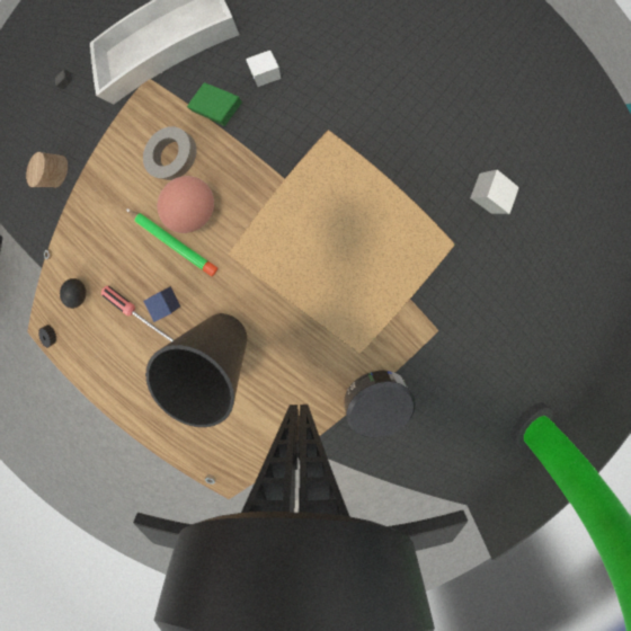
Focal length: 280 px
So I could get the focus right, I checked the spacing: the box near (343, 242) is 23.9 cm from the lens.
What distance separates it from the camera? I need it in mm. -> That's 239 mm.
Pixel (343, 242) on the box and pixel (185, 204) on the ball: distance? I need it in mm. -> Straight line: 142 mm.
